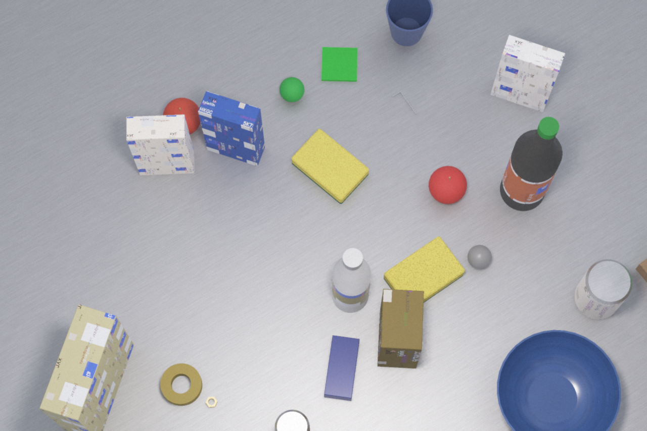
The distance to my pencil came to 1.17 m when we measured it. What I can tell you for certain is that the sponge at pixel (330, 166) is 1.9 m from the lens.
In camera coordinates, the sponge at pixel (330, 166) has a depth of 1.9 m.
